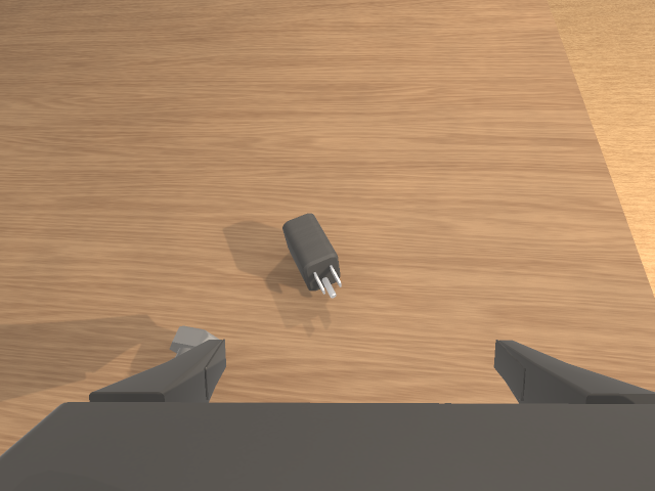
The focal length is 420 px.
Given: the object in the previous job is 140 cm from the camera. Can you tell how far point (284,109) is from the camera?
47.5 cm

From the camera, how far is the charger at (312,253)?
30.3 cm

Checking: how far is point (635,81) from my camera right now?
193.6 cm

